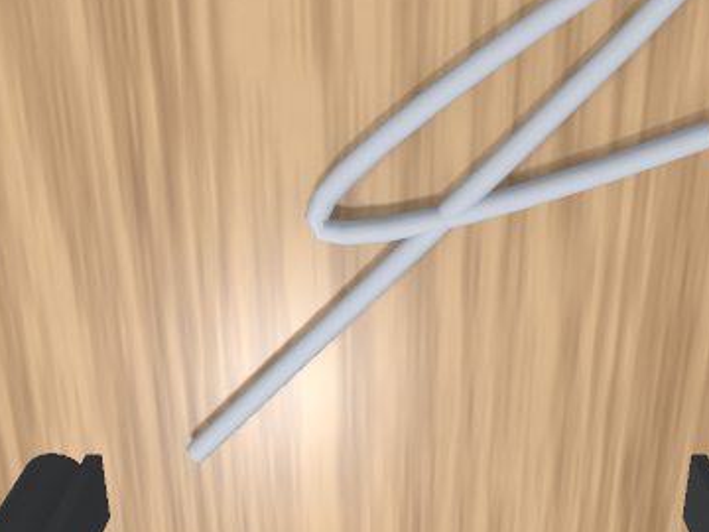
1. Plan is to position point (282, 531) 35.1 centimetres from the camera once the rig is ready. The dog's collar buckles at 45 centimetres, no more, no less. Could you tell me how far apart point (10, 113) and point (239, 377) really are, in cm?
9.7
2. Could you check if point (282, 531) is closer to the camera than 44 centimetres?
Yep
